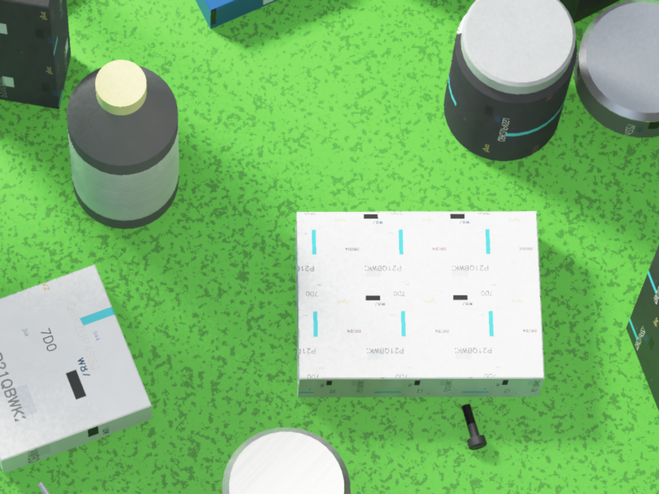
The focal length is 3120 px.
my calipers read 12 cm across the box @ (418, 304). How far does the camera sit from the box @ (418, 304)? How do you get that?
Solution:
True size = 12.0 cm (as stated)
Opposite edges: (297, 305), (540, 303)
Size in pixels = sqrt((540 - 297)^2 + (305 - 303)^2) = 243 px
Distance = focal length * true size / size in pixels = 3120 * 12.0 / 243 = 154.1 cm
